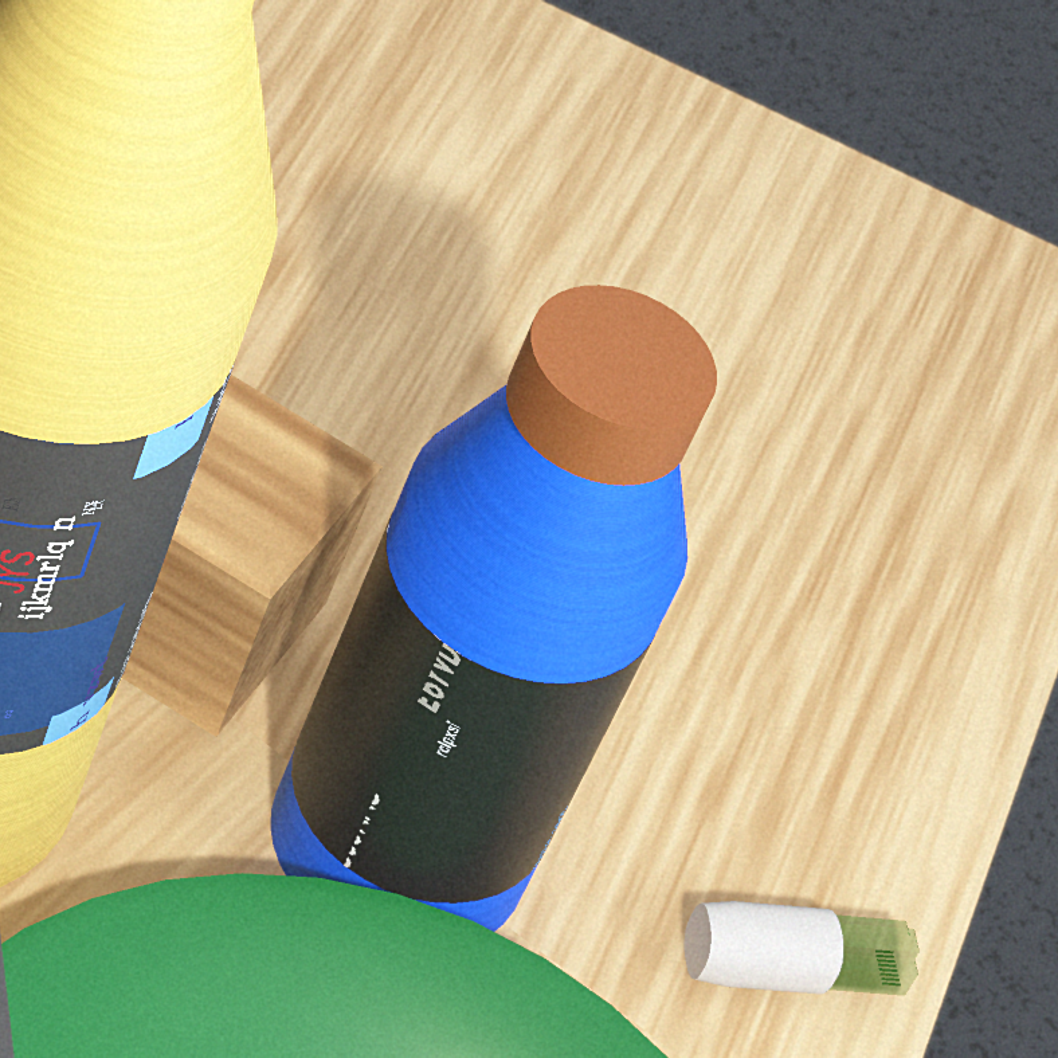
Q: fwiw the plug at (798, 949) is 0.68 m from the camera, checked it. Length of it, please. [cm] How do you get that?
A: Depth = 68.0 cm, as given
Edge pixels: (684, 940), (915, 958)
Span in pixels = √((915 - 684)² + (958 - 940)²) = 232 px
Focal length ≈ 3890 px
True span = depth × span in pixels / focal length = 68.0 × 232 / 3890 = 4.1 cm
